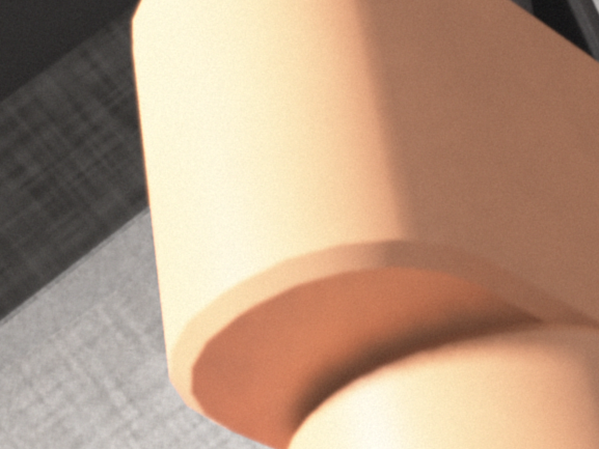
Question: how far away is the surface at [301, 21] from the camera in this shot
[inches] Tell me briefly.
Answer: The depth of the surface at [301, 21] is 10in.

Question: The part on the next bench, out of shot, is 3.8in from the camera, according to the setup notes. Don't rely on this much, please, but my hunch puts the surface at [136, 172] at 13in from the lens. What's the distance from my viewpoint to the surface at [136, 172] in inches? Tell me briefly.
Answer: The camera sees the surface at [136, 172] at a depth of 56in.

